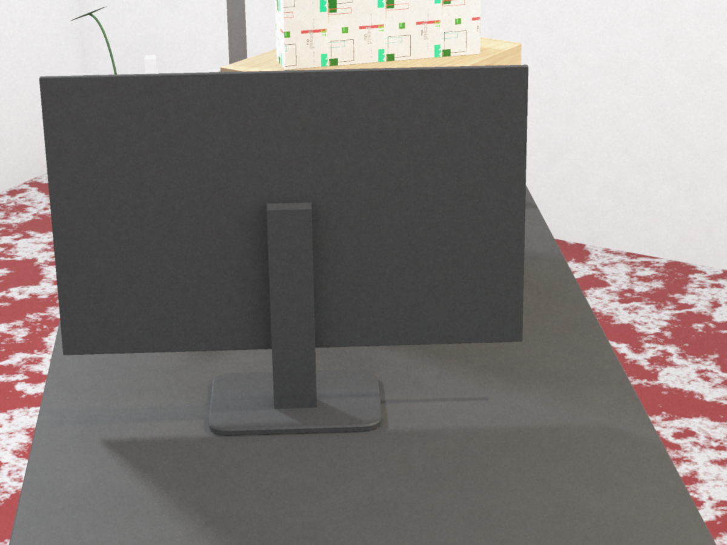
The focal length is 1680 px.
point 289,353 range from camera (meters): 2.1
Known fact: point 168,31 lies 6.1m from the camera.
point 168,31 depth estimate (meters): 6.1
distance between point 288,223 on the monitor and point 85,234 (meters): 0.3
